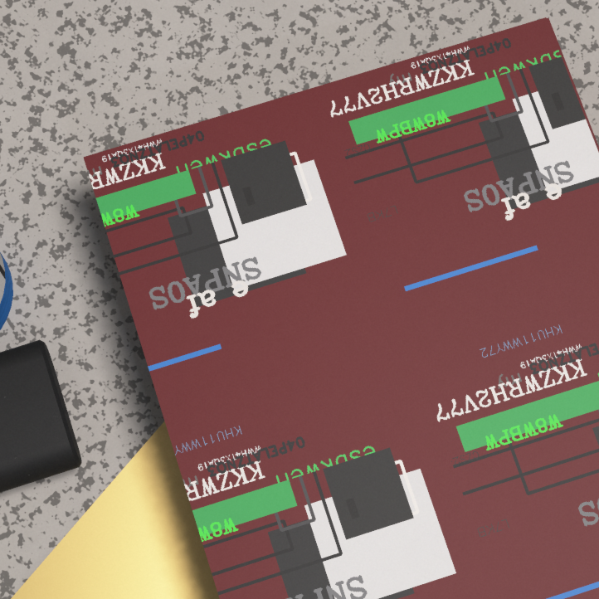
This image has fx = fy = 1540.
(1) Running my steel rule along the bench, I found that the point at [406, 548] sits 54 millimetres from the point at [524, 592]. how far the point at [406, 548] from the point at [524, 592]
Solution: 54 millimetres.
